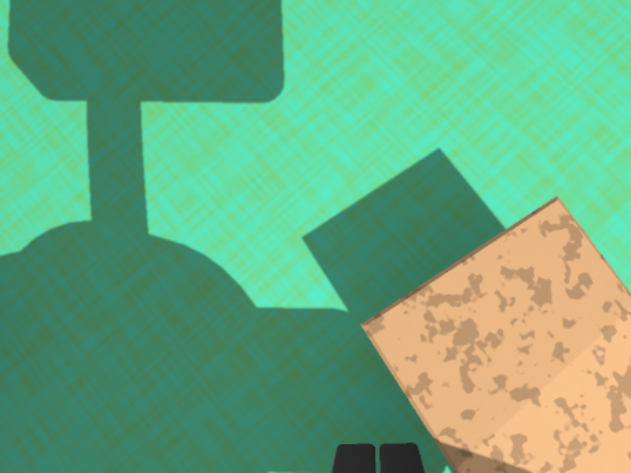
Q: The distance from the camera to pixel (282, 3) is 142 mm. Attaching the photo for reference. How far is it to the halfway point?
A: 71 mm
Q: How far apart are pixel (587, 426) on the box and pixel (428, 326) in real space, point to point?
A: 29 mm
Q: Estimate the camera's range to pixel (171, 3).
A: 148 mm
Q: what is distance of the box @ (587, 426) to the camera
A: 75 mm
